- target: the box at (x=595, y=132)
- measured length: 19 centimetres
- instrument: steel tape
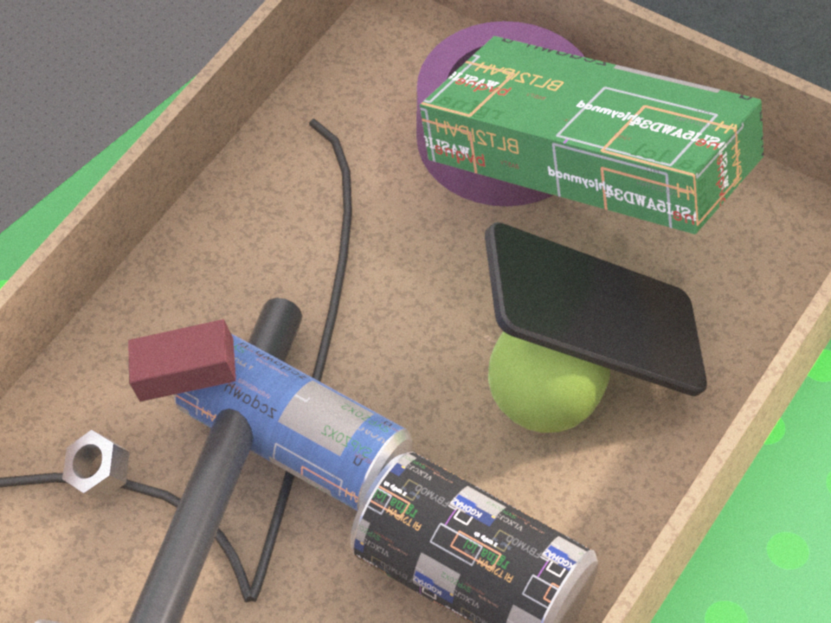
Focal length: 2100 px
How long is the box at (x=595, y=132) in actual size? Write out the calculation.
Physical size ≈ 19.0 cm (given)
There's nothing to calculate: the length is 19.0 cm.
